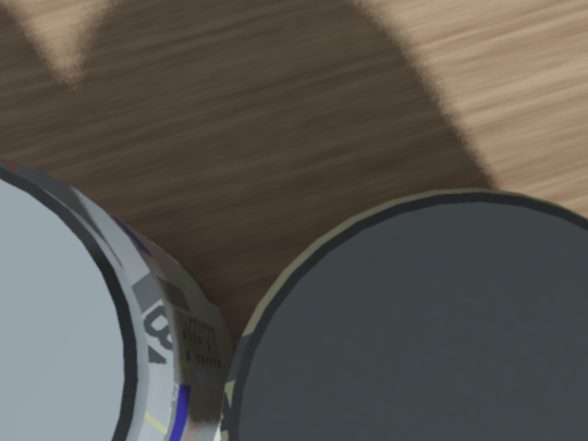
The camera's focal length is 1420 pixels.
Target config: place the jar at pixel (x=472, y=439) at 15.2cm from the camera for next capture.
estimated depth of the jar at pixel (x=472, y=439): 23cm
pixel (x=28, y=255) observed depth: 24.5cm
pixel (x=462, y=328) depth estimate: 23.3cm
